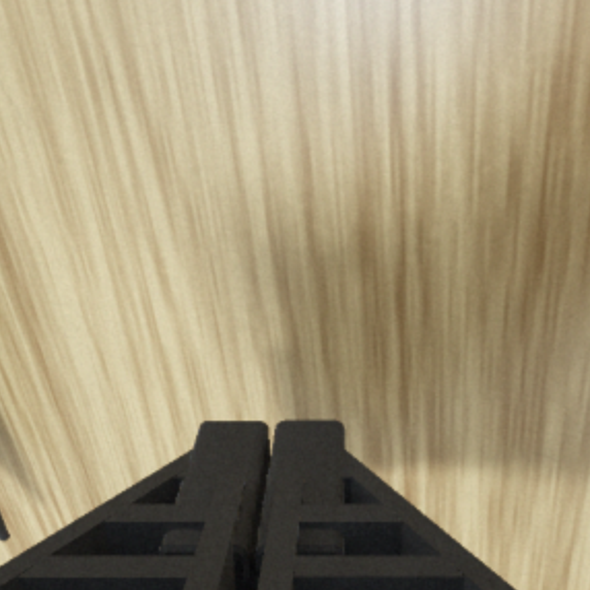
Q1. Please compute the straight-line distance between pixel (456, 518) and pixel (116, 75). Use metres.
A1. Approx. 0.075m.

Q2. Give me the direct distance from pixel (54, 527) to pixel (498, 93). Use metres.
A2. Approx. 0.118m.

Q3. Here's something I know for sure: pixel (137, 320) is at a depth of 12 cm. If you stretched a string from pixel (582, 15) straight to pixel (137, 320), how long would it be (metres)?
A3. Approx. 0.071m.

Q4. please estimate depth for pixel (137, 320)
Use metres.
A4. 0.12m.

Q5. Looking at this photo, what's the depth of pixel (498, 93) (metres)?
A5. Approx. 0.085m.

